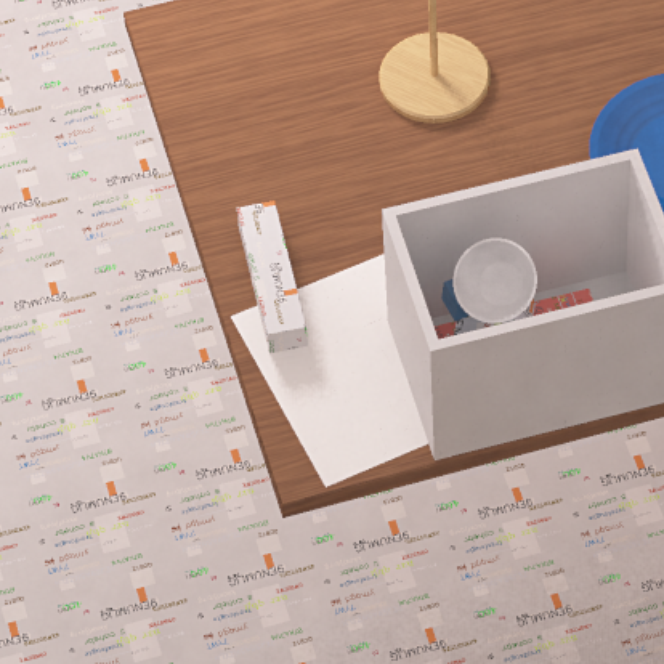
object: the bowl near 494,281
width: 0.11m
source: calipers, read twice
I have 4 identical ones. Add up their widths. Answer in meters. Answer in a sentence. That would be 0.44m.
